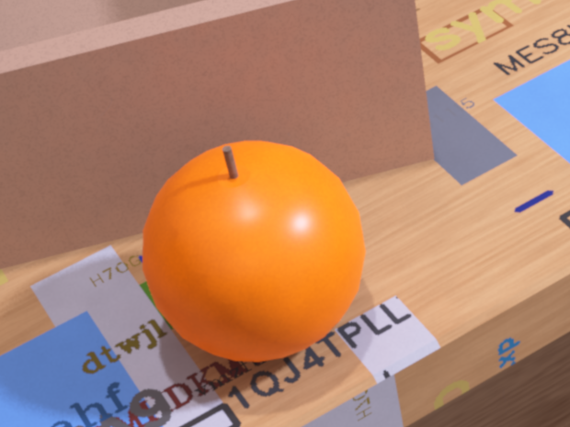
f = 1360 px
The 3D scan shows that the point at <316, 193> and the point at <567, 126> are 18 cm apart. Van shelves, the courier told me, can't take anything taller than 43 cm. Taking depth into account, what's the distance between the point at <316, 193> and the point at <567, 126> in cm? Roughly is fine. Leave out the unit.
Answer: 18
